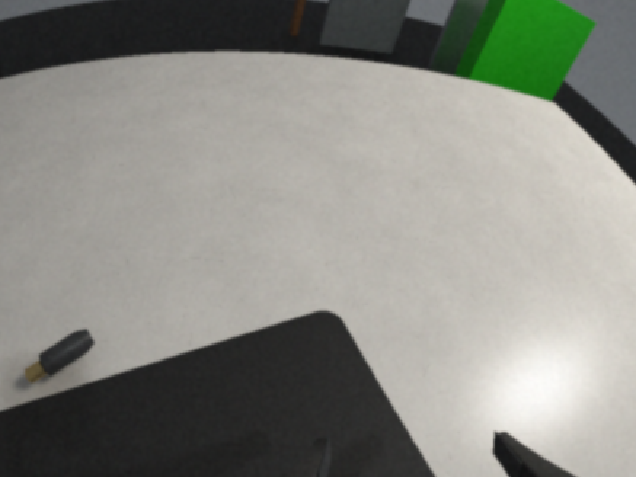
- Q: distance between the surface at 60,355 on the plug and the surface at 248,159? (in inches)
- About 9.1in
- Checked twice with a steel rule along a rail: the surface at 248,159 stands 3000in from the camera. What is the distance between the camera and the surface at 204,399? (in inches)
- About 8in
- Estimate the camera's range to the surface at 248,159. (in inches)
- Roughly 14.1in. The 3000in figure must have the wrong number or unit.
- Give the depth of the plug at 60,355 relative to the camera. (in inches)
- About 7.4in
